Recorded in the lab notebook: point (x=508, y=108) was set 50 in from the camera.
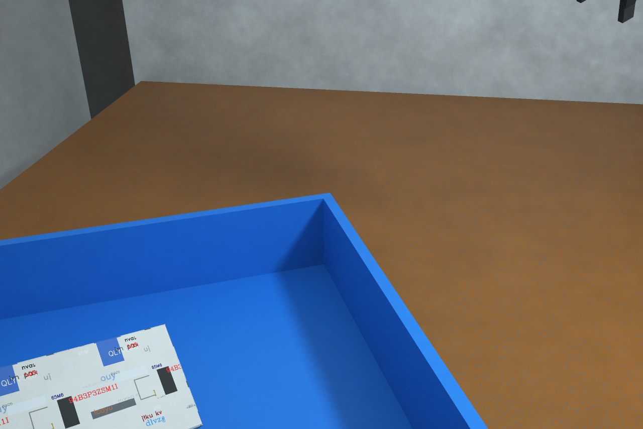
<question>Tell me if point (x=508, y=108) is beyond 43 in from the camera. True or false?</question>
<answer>True.</answer>
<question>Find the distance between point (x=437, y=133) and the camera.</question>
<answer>About 45.7 in.</answer>
